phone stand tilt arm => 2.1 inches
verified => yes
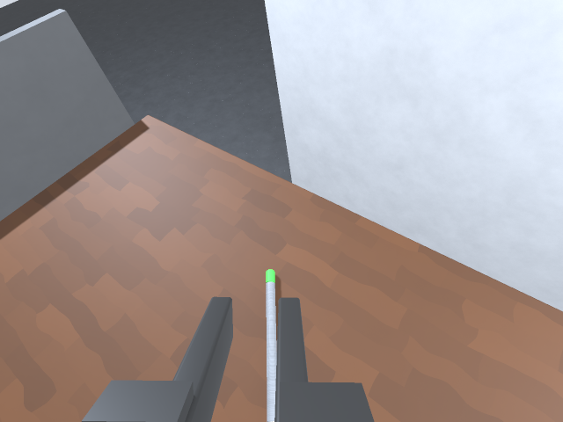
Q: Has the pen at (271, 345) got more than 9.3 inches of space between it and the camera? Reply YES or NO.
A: YES
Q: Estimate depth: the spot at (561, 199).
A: 22.1 inches
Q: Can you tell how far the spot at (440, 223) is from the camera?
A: 31.1 inches
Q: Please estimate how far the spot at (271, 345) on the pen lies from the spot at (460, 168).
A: 21.9 inches
